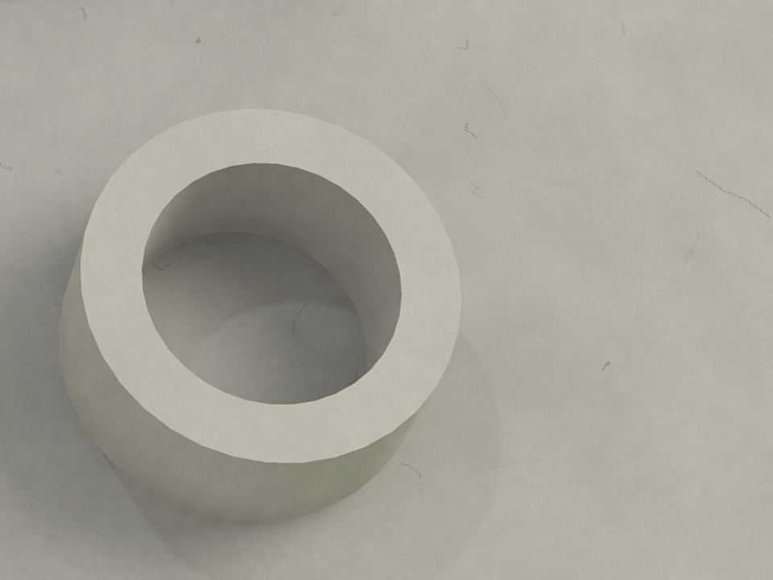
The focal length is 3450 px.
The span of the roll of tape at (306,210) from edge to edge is 11 cm.
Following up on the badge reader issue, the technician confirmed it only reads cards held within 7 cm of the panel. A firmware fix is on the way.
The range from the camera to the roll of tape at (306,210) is 103 cm.
